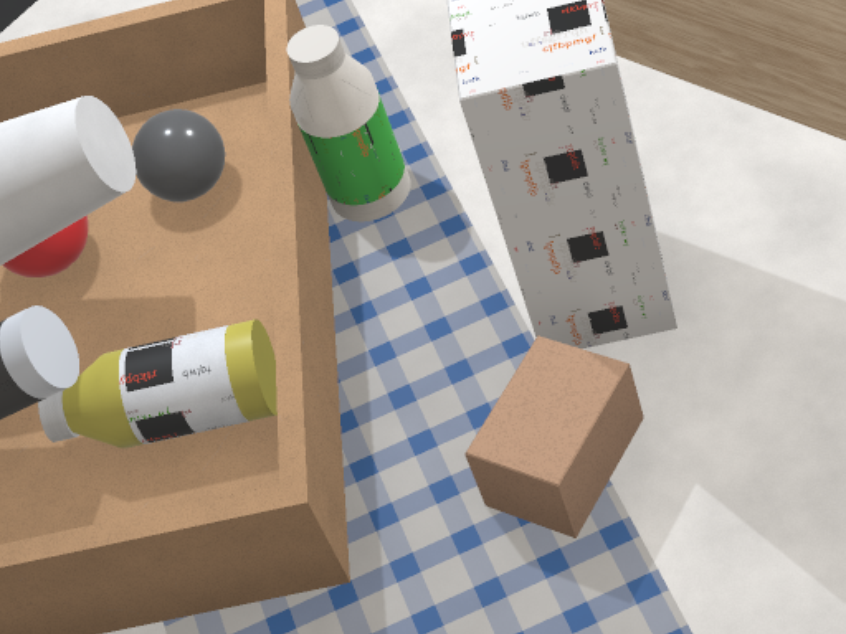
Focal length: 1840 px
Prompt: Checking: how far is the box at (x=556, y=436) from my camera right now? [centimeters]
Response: 89.8 cm

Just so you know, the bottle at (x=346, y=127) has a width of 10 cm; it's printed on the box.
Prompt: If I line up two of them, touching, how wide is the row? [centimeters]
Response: 20 cm

